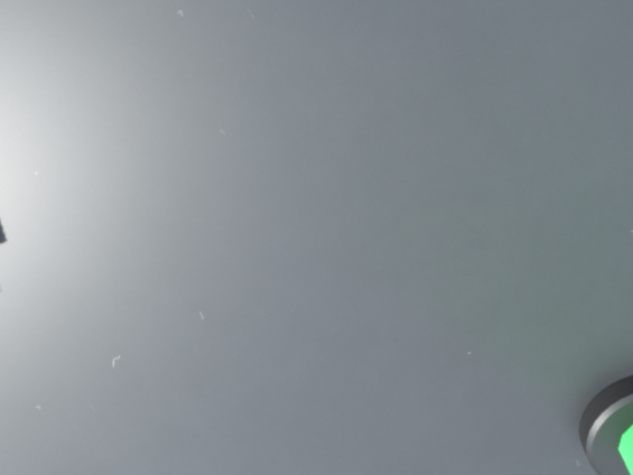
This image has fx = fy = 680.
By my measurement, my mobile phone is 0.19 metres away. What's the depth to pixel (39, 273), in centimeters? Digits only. 43.8
